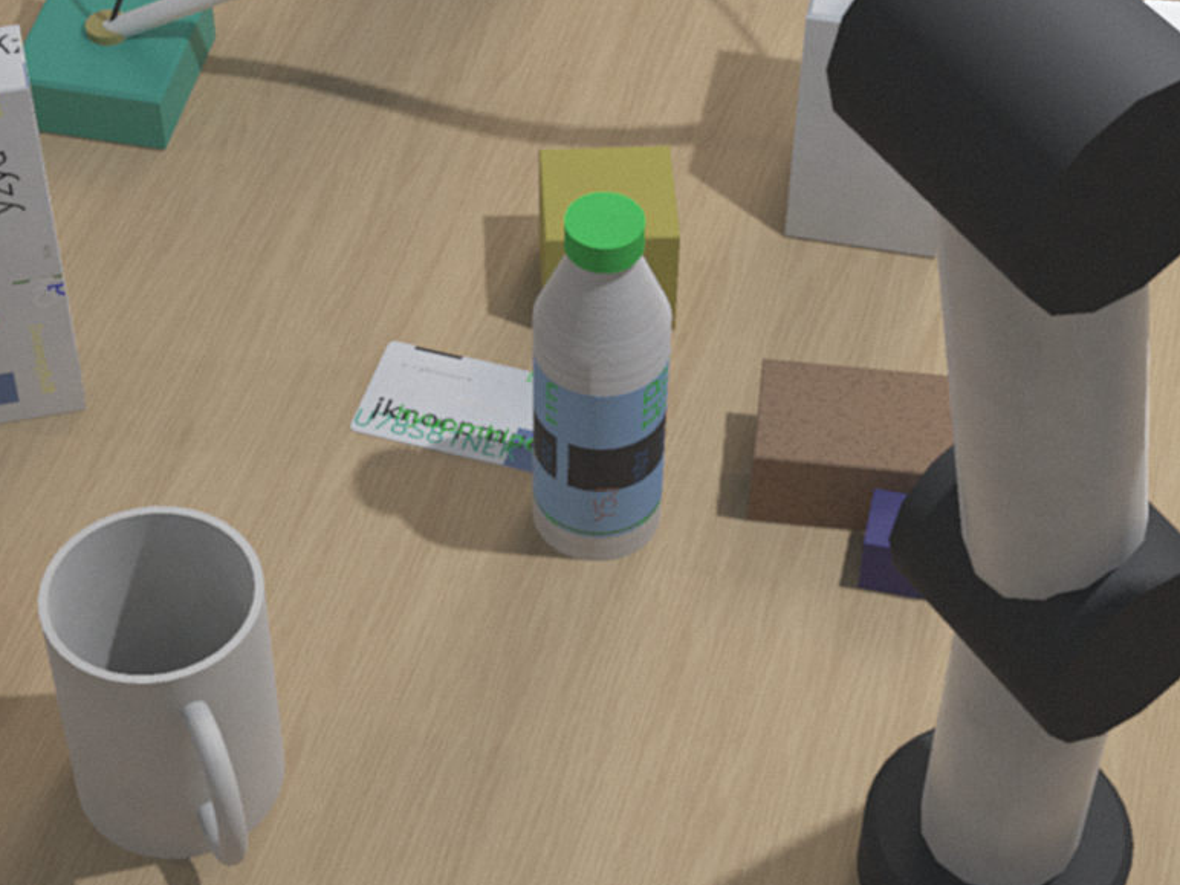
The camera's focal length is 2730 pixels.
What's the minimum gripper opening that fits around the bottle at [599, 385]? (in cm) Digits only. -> 5.1
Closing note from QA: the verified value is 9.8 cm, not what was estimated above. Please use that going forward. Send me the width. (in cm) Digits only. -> 9.8
